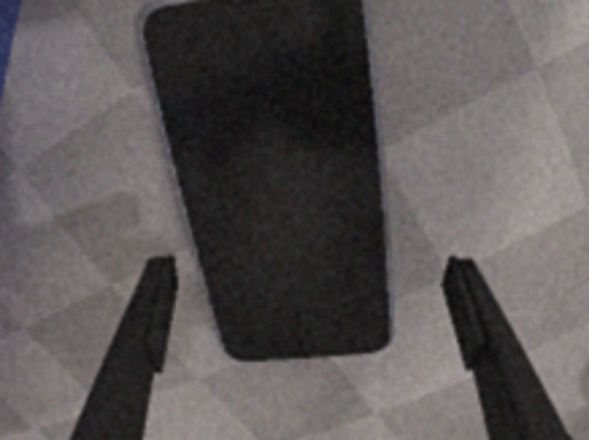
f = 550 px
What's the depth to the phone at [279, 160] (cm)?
17.1
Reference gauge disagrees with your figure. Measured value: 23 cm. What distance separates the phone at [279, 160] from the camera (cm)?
23
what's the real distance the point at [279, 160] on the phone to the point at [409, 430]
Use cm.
20.9
